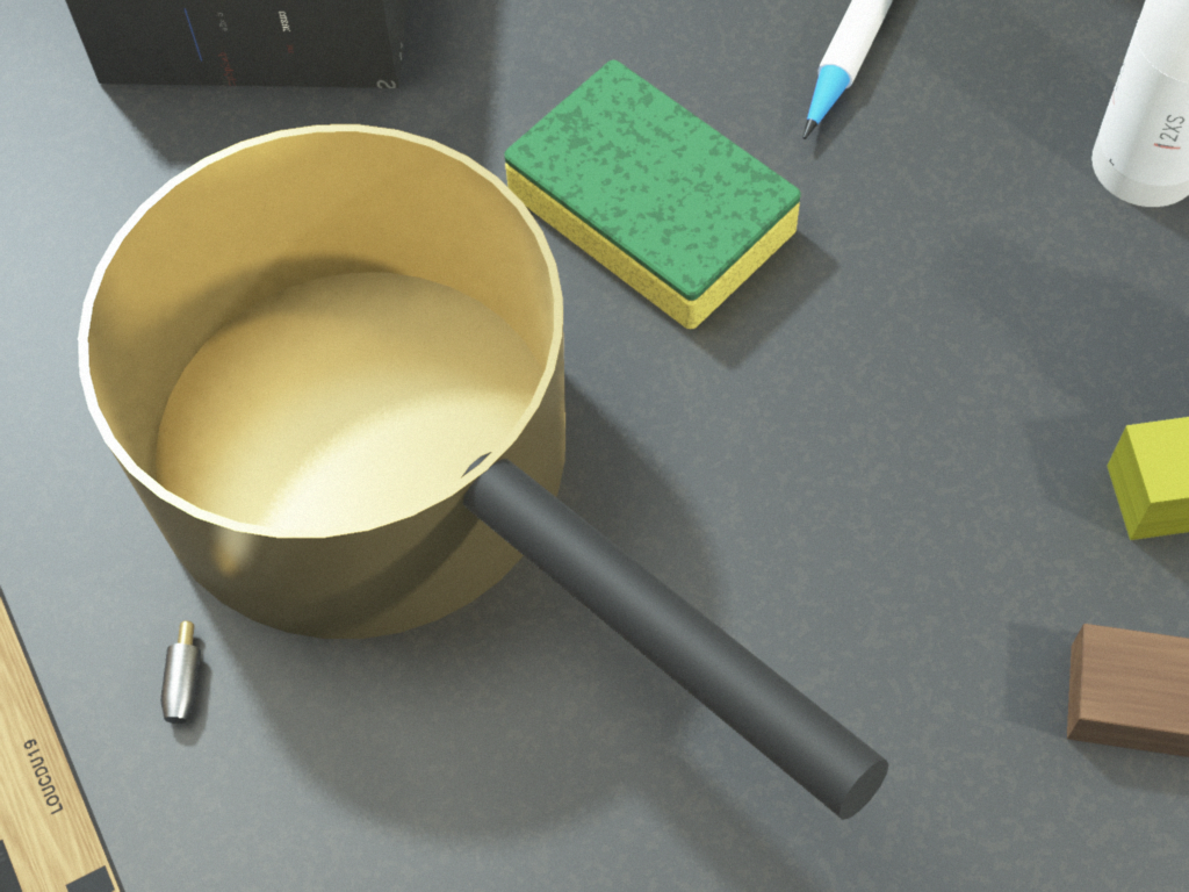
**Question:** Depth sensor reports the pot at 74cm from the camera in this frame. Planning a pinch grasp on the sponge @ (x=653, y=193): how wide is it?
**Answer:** around 7.3cm

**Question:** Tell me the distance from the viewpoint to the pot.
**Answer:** 74cm

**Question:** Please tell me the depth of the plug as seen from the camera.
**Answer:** around 67.7cm

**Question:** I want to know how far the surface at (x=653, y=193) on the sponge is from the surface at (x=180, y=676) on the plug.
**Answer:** around 26.9cm

